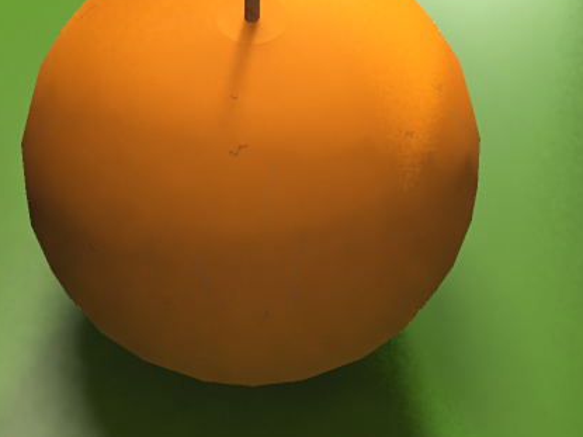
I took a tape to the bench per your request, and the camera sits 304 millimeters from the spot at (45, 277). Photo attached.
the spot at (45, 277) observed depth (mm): 304
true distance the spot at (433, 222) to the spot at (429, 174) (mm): 7
